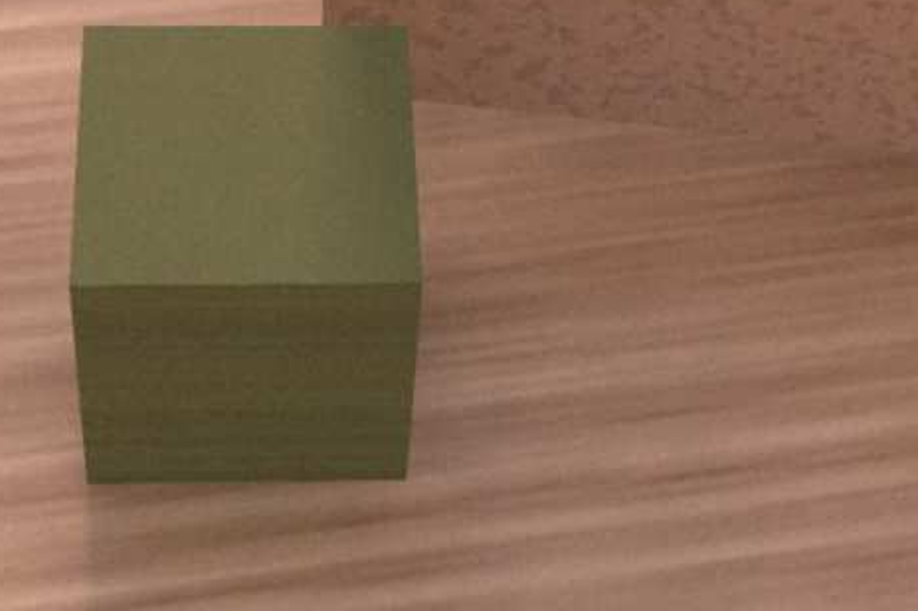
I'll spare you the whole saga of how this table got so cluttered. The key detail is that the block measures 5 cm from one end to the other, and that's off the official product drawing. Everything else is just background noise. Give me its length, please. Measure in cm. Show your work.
Actual size = 5.0 cm, as given
No estimate is needed, so the answer is 5.0 cm.
